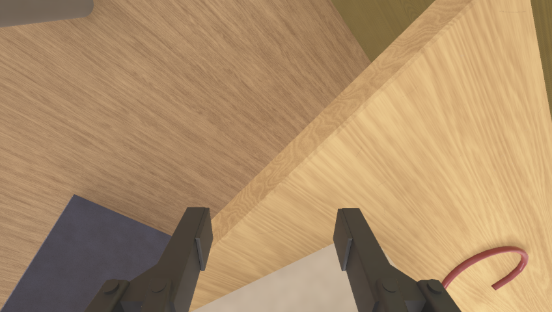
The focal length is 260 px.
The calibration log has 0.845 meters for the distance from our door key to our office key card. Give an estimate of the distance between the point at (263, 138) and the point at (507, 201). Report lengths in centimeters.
About 89.4 centimetres.
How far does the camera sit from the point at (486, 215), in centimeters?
Looks like 25.4 centimetres.
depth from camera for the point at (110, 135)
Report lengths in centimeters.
Depth: 92.5 centimetres.
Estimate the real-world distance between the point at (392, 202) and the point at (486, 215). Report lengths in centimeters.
Close to 12.6 centimetres.
